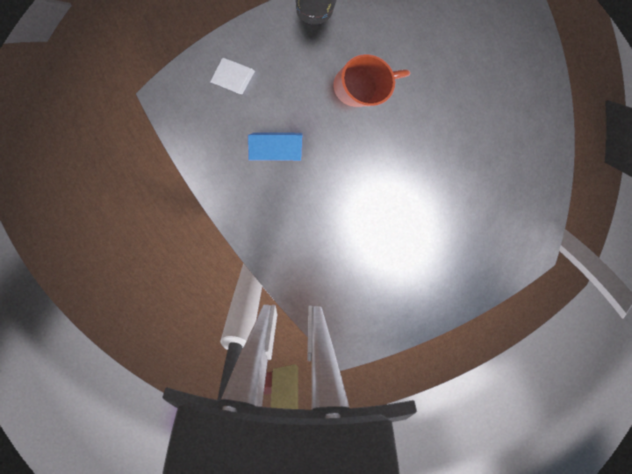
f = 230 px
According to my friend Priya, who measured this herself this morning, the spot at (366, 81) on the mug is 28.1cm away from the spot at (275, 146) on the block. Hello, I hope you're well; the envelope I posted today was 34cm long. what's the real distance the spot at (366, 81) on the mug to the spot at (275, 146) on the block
28.1cm
